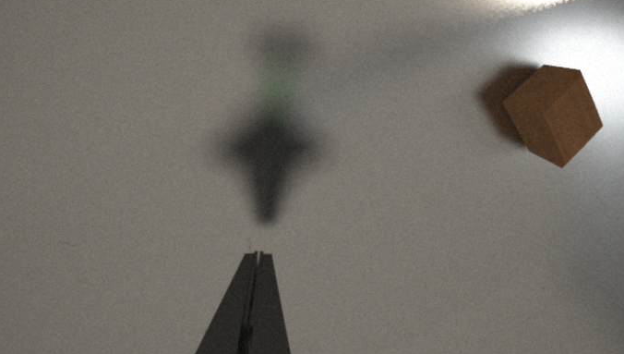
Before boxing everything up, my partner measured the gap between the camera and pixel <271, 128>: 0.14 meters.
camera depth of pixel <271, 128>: 0.14 meters
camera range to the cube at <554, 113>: 0.12 meters
